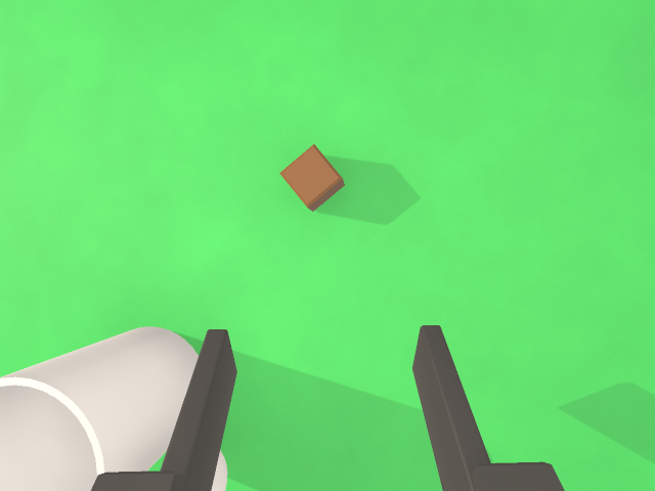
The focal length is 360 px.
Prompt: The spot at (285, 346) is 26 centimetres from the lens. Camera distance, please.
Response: In camera coordinates, the spot at (285, 346) has a depth of 26 centimetres.

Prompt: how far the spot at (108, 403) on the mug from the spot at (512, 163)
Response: The Euclidean distance from the spot at (108, 403) on the mug to the spot at (512, 163) measures 27.5 centimetres.

